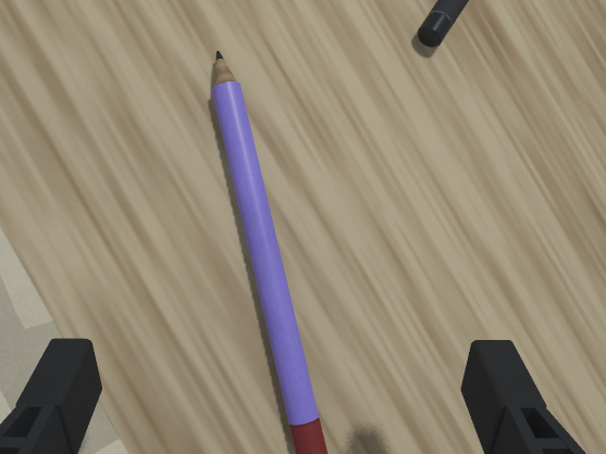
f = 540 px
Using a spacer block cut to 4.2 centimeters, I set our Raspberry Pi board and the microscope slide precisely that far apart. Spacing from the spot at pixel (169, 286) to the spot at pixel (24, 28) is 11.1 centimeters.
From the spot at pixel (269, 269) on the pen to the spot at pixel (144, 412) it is 6.8 centimeters.
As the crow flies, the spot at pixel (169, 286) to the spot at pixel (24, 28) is 11.1 centimeters.
